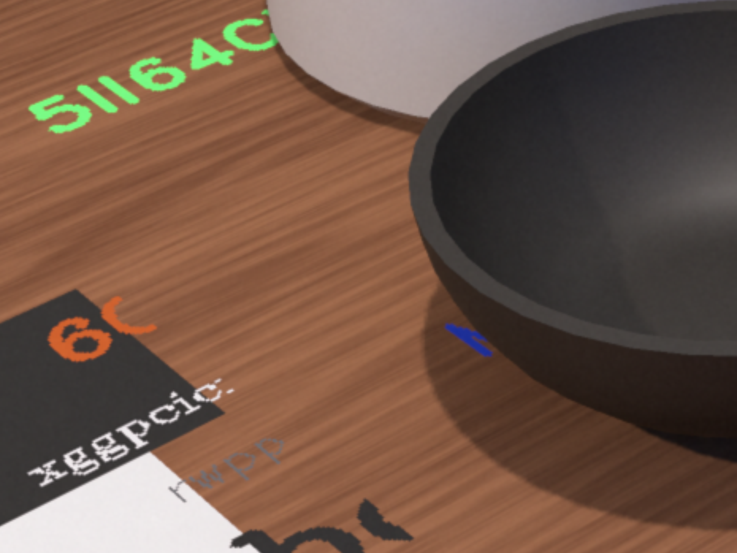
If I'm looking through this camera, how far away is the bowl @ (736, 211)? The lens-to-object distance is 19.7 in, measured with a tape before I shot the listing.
19.7 in
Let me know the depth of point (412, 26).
20.9 in
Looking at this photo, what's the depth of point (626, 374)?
16.4 in
